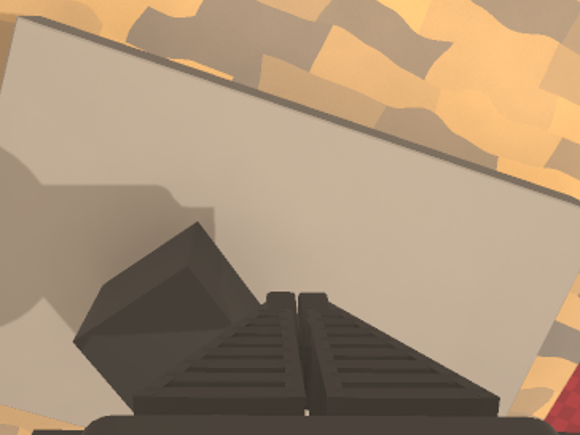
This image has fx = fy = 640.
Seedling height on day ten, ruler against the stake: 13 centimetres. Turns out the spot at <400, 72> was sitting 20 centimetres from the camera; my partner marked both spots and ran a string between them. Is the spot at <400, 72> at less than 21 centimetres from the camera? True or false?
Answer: true
